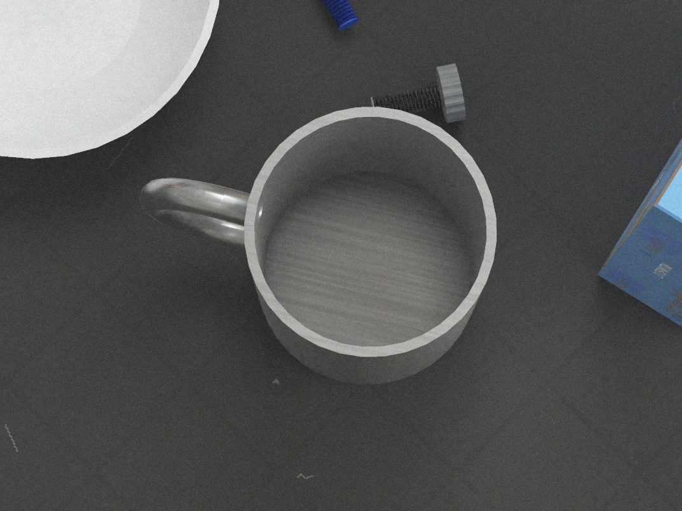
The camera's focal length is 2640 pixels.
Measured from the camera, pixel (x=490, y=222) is 78cm away.
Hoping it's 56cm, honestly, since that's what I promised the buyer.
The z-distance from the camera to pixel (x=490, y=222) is 78cm.
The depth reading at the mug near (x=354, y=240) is 88cm.
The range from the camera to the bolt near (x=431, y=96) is 88cm.
